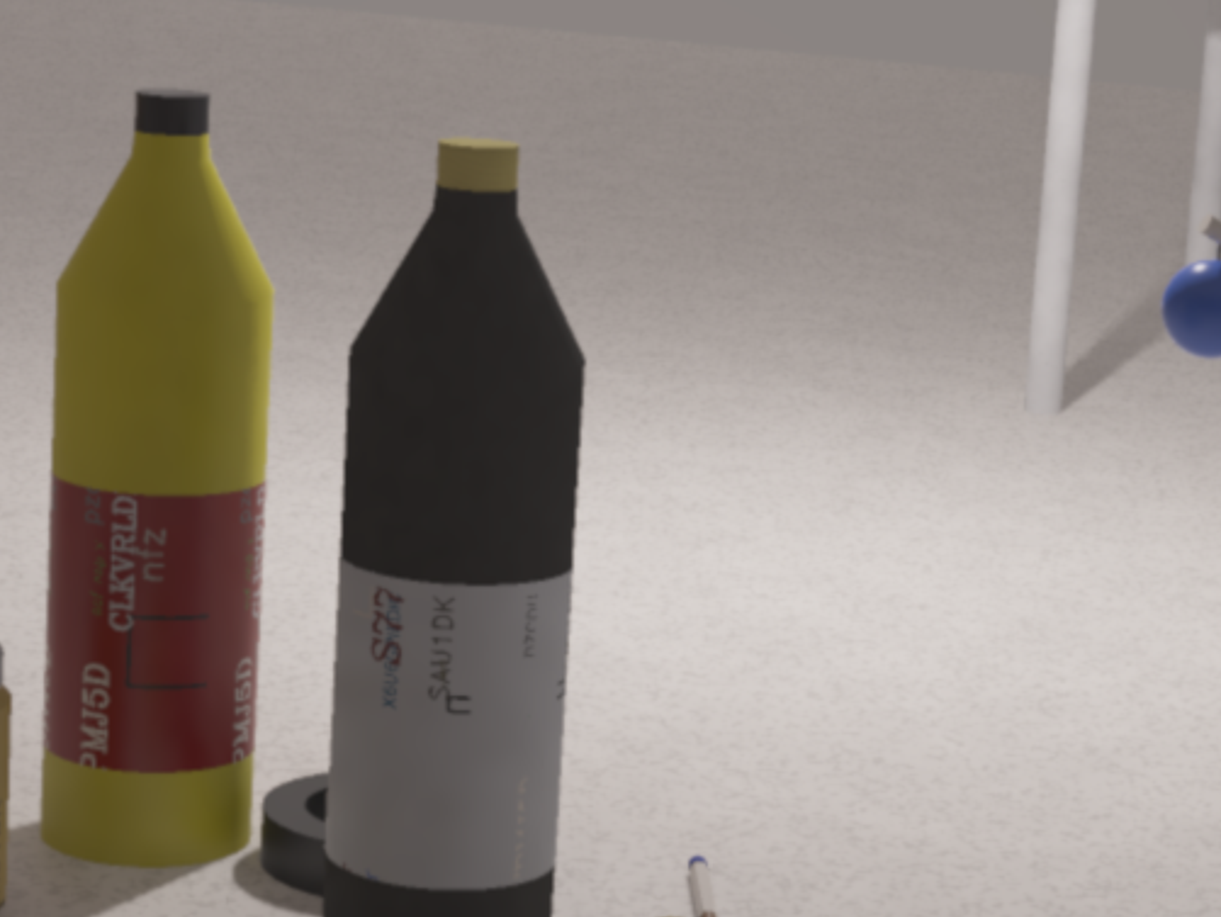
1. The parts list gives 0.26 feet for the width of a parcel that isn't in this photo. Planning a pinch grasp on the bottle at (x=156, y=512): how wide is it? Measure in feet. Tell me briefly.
Close to 0.3 feet.
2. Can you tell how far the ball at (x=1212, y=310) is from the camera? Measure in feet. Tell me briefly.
Around 4.7 feet.
